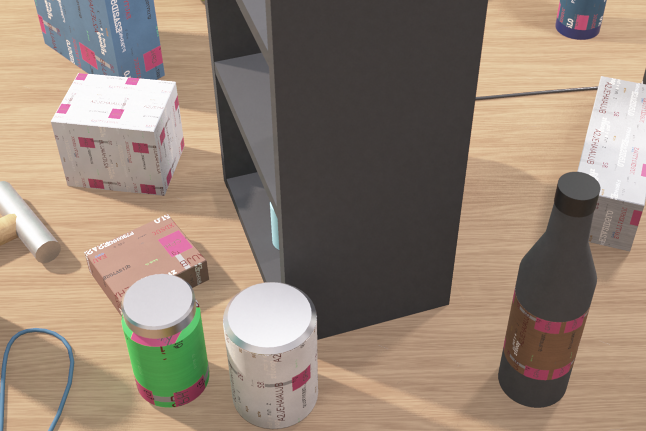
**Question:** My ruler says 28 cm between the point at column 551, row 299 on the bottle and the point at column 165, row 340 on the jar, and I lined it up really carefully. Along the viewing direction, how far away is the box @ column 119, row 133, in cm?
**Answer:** The depth is 90 cm.

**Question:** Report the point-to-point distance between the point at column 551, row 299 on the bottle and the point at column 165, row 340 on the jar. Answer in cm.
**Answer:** You said it's 28 cm.

